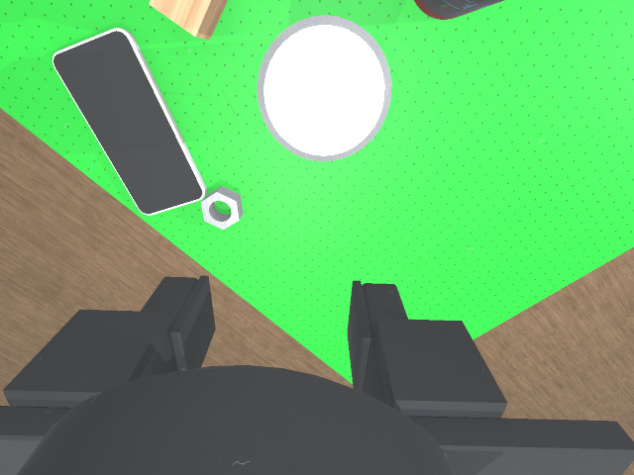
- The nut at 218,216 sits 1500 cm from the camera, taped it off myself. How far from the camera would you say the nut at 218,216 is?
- About 31.6 cm, going by the photo. Is 1500 cm a typo?
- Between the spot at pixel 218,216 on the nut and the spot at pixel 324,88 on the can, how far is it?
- 19 cm.
